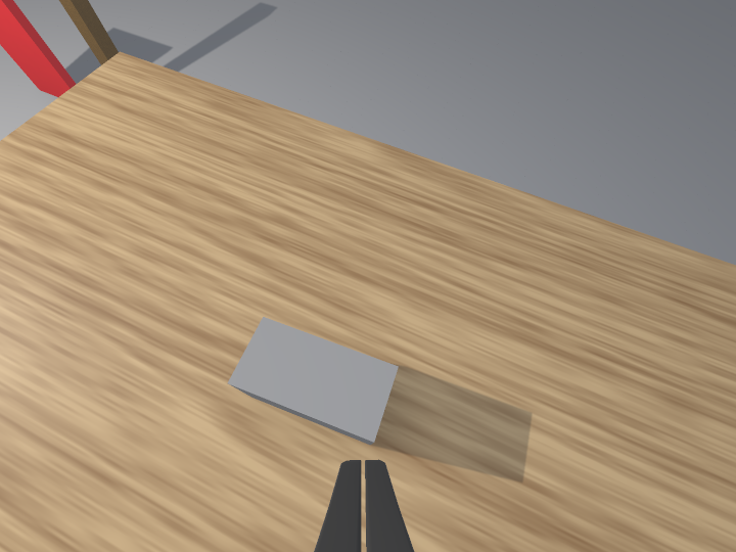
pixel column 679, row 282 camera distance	330 millimeters
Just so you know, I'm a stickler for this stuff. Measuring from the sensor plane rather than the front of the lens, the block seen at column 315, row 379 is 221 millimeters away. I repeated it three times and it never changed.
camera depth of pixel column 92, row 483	242 millimeters
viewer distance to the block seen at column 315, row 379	221 millimeters
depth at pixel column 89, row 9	1323 millimeters
